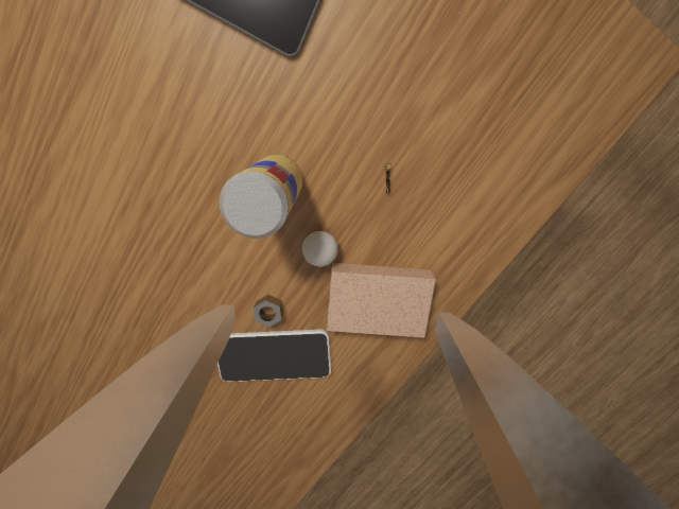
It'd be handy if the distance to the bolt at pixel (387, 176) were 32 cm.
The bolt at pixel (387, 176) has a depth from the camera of 40.4 cm.
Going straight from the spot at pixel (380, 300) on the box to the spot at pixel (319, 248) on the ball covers 9.6 cm.
